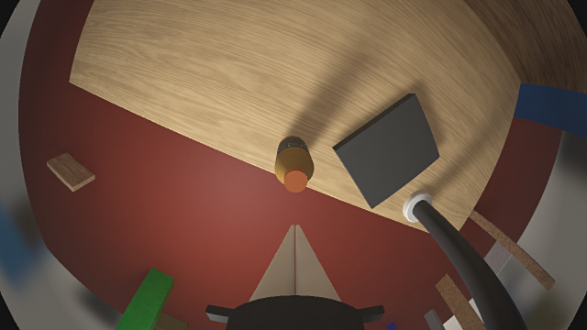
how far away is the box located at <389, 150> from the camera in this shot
37.8 centimetres.
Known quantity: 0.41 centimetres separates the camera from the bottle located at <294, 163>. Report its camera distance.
I think there's been a mix-up: it looks like 26.7 centimetres, not 0.41 centimetres.
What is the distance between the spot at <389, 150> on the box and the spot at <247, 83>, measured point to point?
31.6 centimetres.
